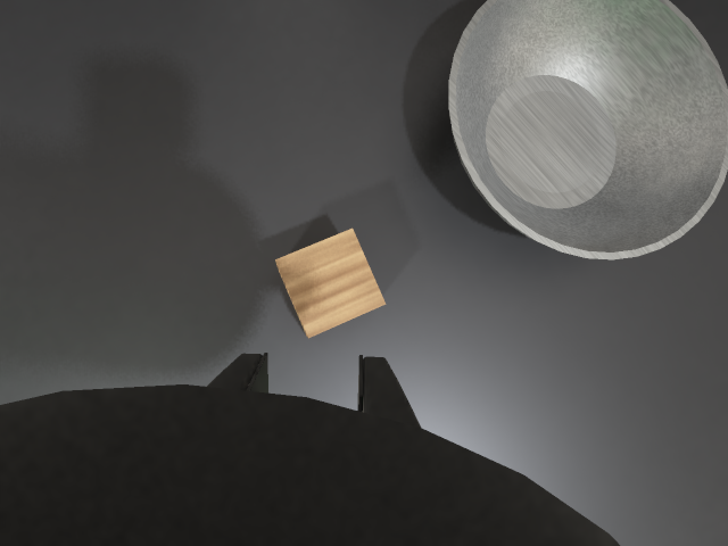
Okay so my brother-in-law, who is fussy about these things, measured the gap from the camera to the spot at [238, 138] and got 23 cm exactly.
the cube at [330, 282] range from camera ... 19 cm
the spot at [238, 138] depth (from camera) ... 23 cm
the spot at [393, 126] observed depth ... 24 cm
